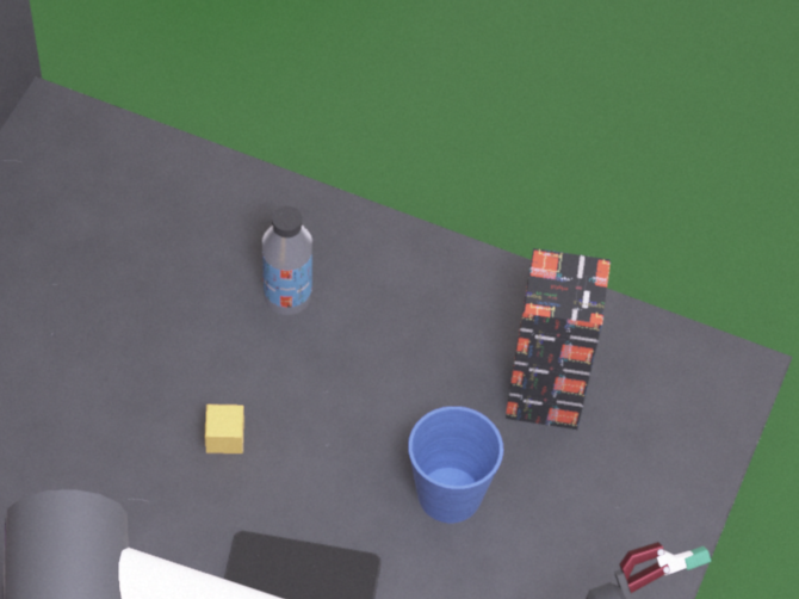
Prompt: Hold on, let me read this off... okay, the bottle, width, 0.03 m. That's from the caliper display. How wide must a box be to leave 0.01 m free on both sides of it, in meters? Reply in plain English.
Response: That comes to 0.05 m.

